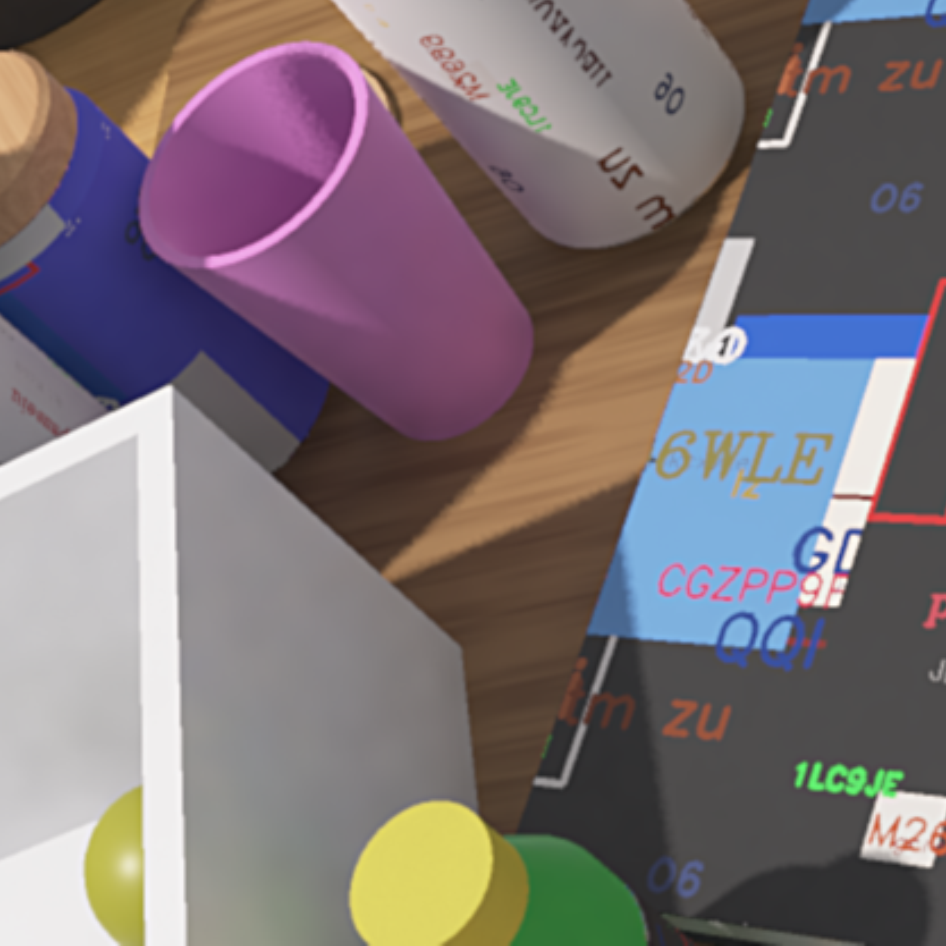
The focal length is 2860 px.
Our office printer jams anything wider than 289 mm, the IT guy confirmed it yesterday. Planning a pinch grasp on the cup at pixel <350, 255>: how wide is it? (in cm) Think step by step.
Distance from the camera ≈ 68.6 cm
Edges: (279, 343), (417, 155)
Apparent span = √((417 − 279)² + (343 − 155)²) = 233 px
Real span = distance from the camera × apparent span ÷ focal length = 68.6 × 233 ÷ 2860 = 5.6 cm
